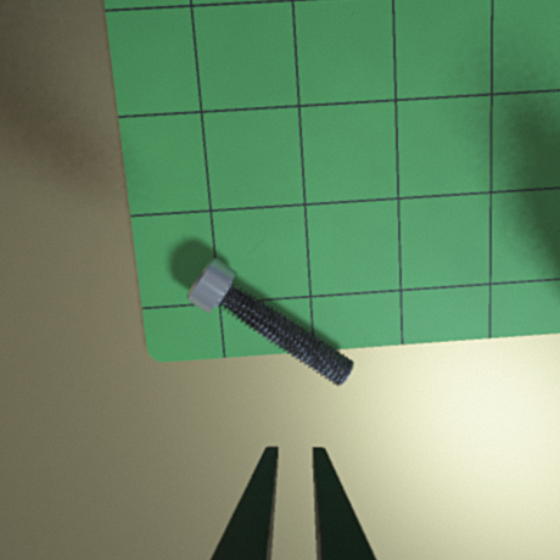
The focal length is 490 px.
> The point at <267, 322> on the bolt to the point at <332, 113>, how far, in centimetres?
10.6 cm
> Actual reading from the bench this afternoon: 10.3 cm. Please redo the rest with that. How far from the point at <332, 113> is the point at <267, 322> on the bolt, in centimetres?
10.3 cm
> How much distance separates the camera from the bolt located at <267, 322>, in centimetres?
23.2 cm
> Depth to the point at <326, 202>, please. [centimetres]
24 cm
